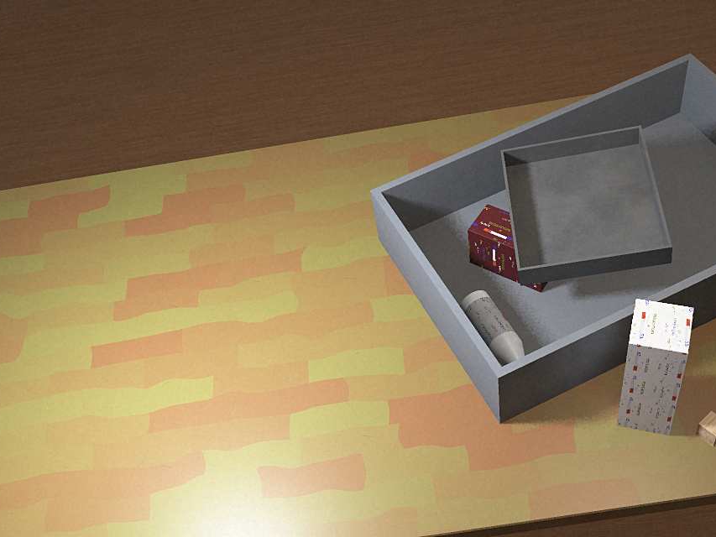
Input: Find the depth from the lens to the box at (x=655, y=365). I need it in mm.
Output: Around 1187 millimetres.
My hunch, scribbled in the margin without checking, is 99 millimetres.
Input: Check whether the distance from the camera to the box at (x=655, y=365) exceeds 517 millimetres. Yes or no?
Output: yes
